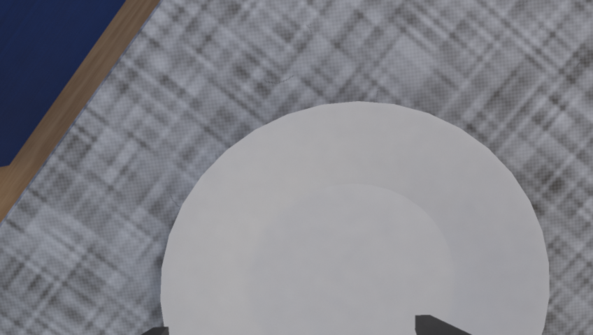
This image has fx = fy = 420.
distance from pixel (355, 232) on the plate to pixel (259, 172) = 2.4 inches
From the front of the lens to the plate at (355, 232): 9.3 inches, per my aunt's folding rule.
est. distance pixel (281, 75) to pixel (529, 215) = 5.9 inches
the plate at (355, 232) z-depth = 9.3 inches
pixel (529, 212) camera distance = 8.6 inches
